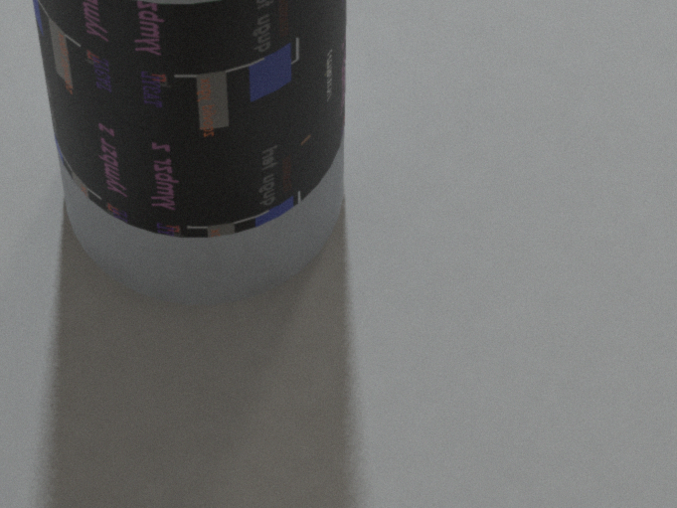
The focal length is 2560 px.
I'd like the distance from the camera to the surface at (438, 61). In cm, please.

About 82.9 cm.

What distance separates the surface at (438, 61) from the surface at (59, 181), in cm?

It comes to 12.9 cm.

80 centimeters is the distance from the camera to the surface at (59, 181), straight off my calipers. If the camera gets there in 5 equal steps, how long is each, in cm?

That would be 16 cm.

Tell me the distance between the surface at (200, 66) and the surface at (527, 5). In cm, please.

Straight line: 19.6 cm.

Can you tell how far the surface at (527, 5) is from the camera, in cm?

It's 83.6 cm away.

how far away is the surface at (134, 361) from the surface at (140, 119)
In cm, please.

Straight line: 10.1 cm.

